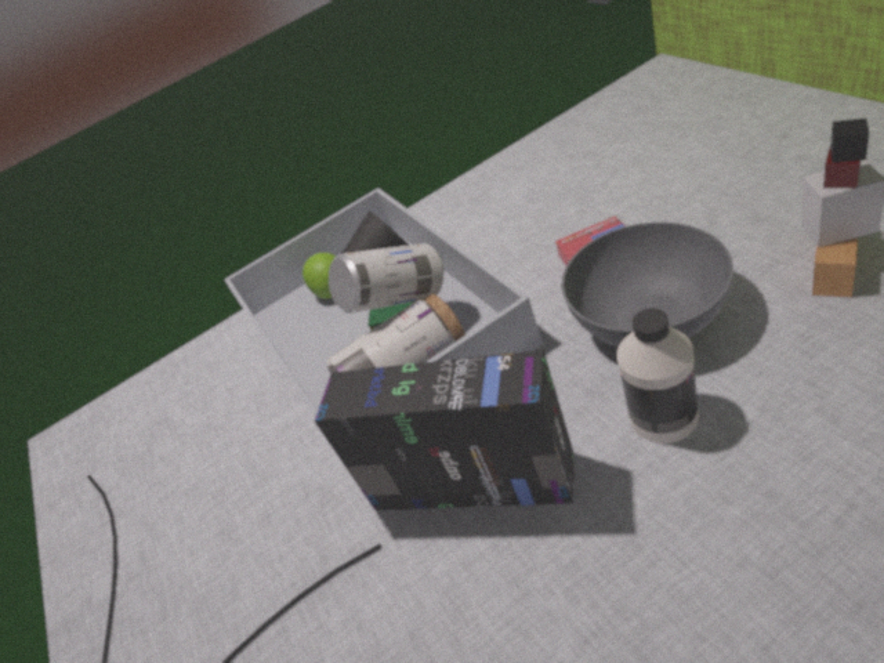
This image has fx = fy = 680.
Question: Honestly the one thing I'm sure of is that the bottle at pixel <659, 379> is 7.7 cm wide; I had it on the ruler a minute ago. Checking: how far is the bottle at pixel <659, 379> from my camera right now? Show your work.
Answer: Physical size ≈ 7.7 cm (from the question)
Endpoints: (621, 379), (694, 371)
Size in the image = √((694 - 621)² + (379 - 371)²) = 73 px
Depth = focal length · physical size / size in the image = 680 · 7.7 / 73 = 71.7 cm
